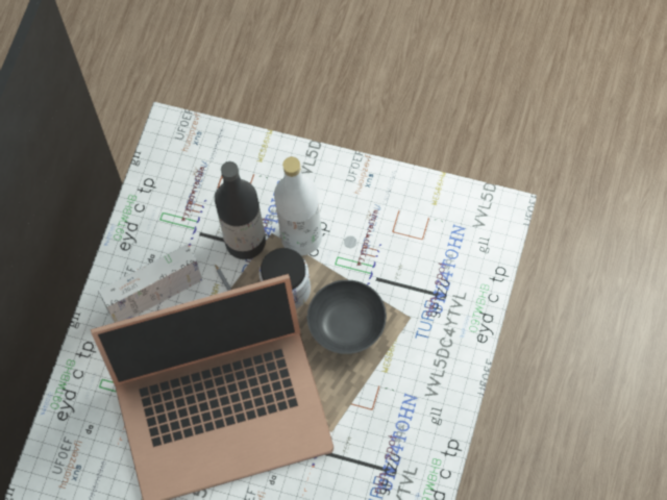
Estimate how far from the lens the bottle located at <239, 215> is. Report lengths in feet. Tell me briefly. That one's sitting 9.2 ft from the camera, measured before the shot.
The depth is 9.2 ft.
